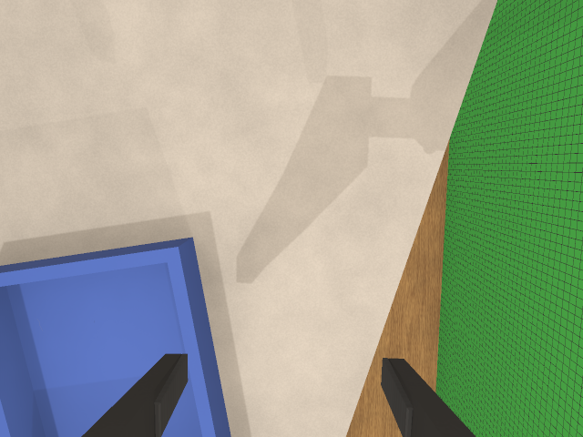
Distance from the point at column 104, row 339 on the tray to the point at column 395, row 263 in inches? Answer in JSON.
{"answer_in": 5}
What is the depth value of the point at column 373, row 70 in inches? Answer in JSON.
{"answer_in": 6}
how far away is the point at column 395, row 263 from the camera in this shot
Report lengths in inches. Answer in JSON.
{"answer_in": 7}
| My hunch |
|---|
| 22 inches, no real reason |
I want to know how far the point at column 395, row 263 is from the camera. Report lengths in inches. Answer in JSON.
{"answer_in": 7}
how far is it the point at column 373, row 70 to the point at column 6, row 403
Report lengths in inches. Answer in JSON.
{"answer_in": 8}
